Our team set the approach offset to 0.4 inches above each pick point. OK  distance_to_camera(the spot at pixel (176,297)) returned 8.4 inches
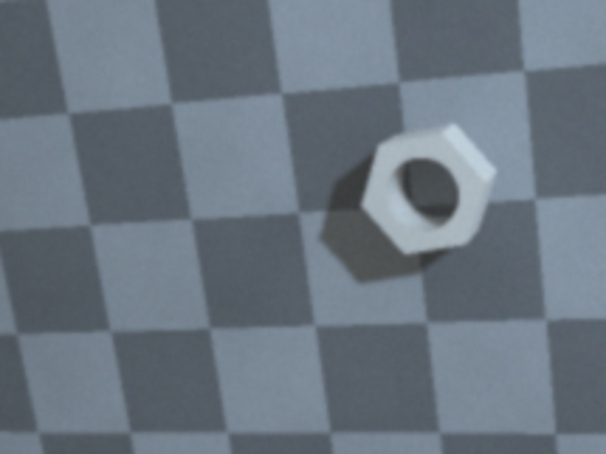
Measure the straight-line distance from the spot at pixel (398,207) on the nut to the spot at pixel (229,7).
In the real scene, the spot at pixel (398,207) on the nut and the spot at pixel (229,7) are separated by 1.9 inches, point to point.
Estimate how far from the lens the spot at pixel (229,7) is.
The spot at pixel (229,7) is at a depth of 7.7 inches.
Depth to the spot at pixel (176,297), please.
Seen from the camera, the spot at pixel (176,297) lies at a depth of 8.4 inches.
